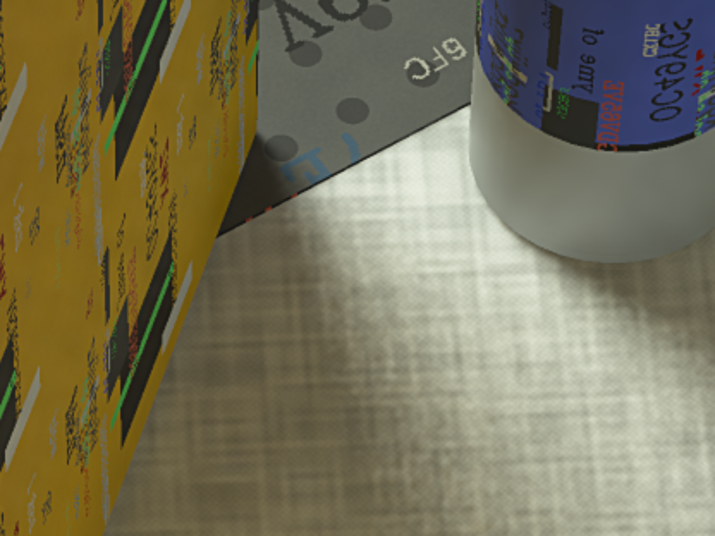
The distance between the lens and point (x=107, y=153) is 101.8 centimetres.
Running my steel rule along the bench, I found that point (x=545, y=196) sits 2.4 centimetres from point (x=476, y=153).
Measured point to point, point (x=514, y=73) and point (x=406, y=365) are 6.9 centimetres apart.
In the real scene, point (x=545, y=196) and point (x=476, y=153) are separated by 2.4 centimetres, point to point.
